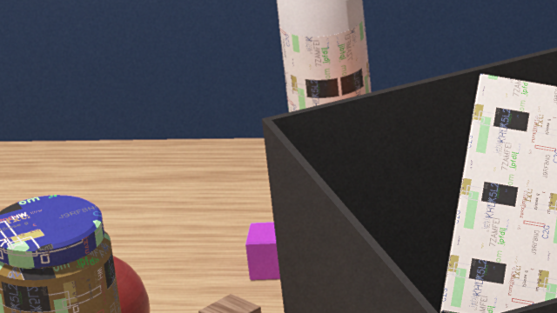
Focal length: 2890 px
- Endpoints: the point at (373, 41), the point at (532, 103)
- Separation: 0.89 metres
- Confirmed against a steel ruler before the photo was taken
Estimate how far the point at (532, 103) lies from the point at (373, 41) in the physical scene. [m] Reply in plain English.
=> Based on your figure, 0.89 metres.
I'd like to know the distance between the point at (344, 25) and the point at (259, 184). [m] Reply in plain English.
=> I get 0.19 metres.
